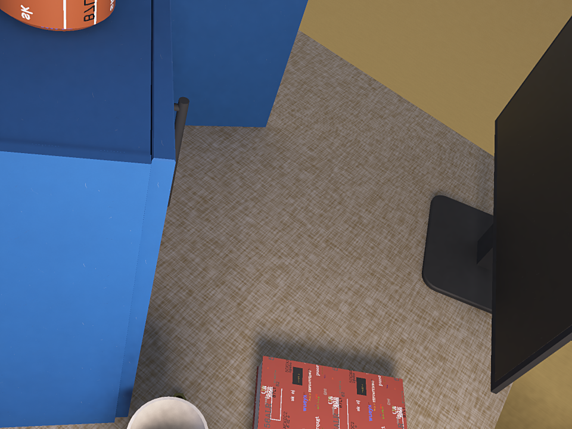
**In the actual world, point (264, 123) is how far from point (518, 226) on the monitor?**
Approximately 464 millimeters

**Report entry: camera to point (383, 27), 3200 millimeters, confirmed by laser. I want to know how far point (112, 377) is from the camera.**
Approximately 613 millimeters

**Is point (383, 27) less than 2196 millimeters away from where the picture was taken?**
No

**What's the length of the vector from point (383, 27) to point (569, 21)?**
Approximately 2263 millimeters

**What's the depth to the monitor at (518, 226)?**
Approximately 920 millimeters

